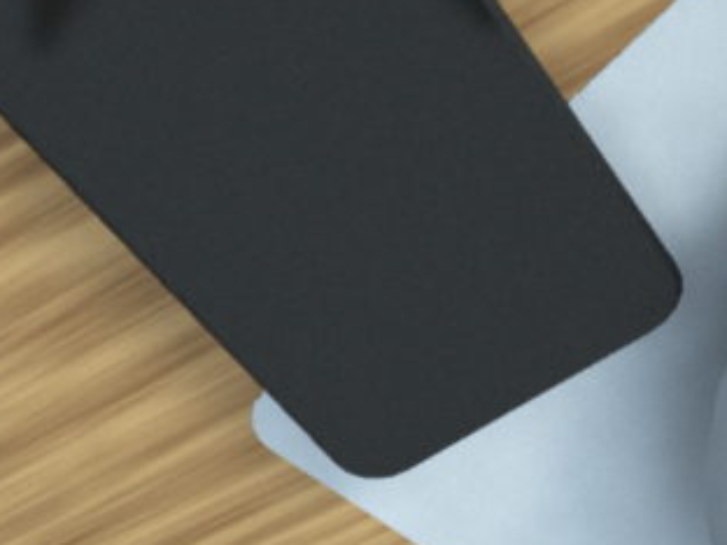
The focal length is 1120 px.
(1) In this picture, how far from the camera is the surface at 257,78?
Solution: About 18.1 cm
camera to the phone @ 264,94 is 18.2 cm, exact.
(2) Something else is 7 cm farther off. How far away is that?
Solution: 25.2 cm
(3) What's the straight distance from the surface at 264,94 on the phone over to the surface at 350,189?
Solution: About 2.3 cm
